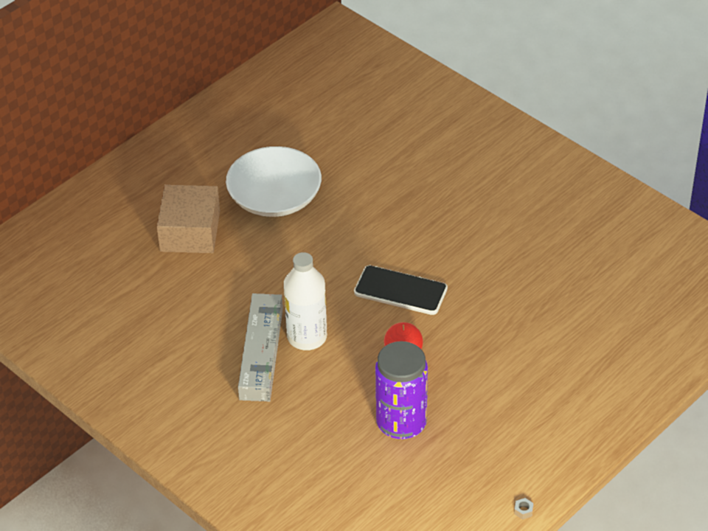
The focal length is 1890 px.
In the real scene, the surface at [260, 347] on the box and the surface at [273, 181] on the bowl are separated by 0.41 metres, point to point.
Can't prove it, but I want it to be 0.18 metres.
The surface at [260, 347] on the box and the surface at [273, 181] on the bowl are 0.41 metres apart.
